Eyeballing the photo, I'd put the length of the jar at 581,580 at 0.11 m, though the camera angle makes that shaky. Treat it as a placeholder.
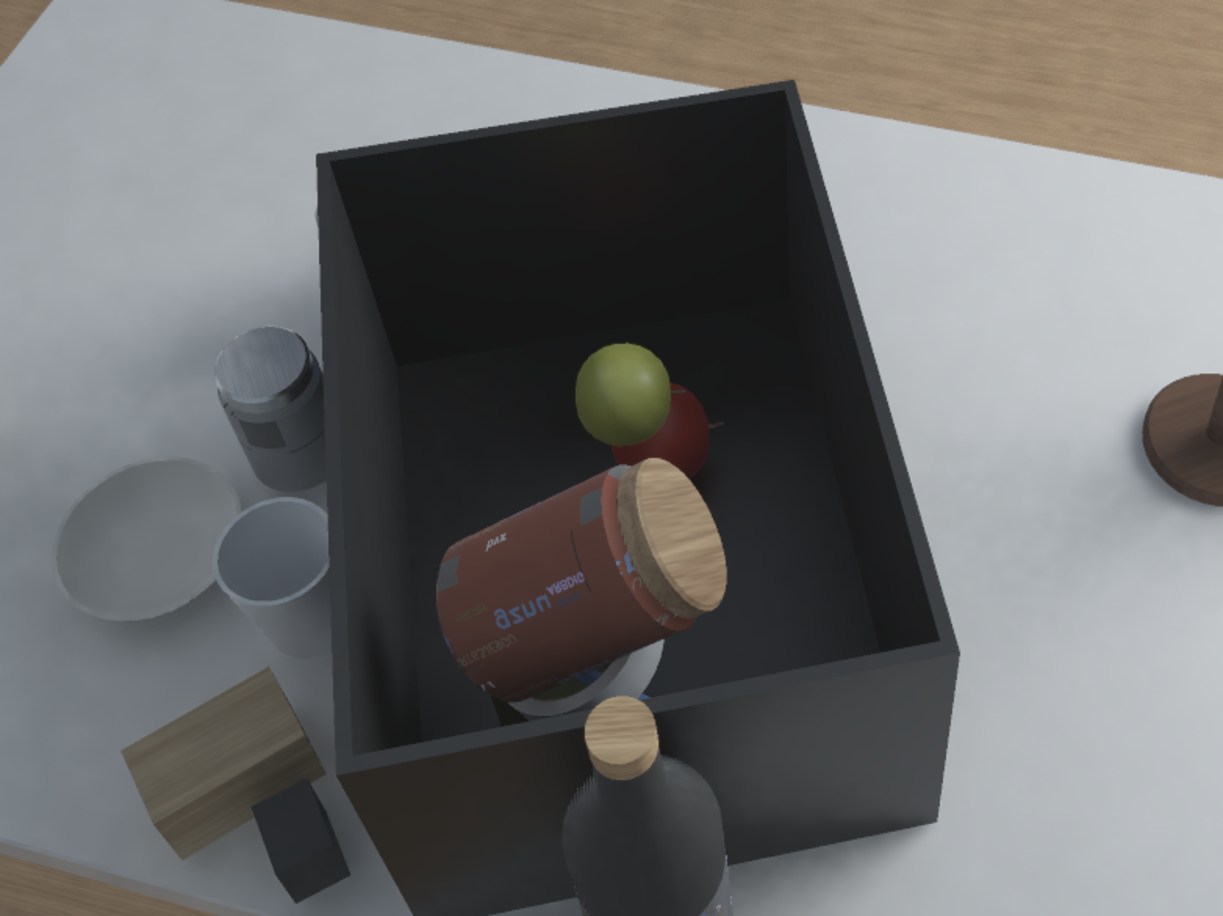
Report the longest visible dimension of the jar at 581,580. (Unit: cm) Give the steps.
Depth ≈ 87.5 cm
Endpoints: (446, 638), (712, 520)
Span in pixels = √((712 - 446)² + (638 - 520)²) = 291 px
Focal length ≈ 1710 px
Actual span = depth × span in pixels / focal length = 87.5 × 291 / 1710 = 14.9 cm
